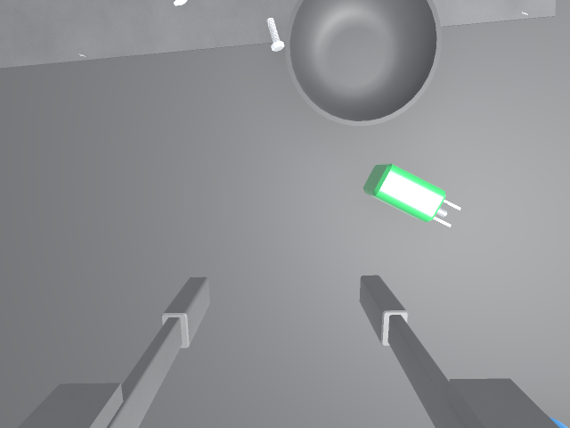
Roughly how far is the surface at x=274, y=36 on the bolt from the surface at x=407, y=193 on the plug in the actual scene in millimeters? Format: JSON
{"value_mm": 137}

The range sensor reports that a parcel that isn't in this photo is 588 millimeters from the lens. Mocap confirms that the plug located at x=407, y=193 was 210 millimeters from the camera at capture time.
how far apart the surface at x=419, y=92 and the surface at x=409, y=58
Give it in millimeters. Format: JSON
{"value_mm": 32}

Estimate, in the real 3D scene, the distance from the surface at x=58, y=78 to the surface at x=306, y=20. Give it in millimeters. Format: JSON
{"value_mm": 193}

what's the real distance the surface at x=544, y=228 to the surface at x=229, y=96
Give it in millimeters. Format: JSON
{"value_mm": 271}

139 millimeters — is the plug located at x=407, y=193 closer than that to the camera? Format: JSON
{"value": false}

